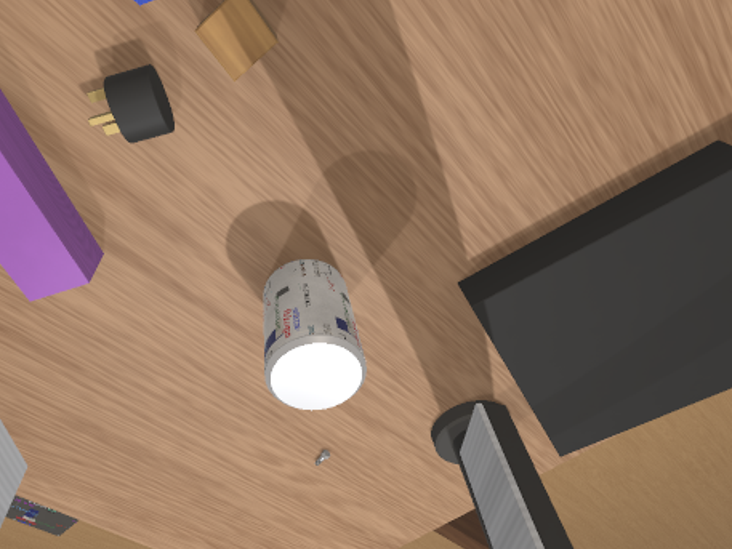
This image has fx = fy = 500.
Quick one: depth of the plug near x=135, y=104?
Approx. 0.304 metres
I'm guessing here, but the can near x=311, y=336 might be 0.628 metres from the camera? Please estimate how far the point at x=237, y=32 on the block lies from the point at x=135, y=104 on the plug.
Approx. 0.077 metres
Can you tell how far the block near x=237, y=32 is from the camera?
Approx. 0.296 metres
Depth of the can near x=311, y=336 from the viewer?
Approx. 0.333 metres
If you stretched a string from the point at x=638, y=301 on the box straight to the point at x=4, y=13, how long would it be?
Approx. 0.516 metres
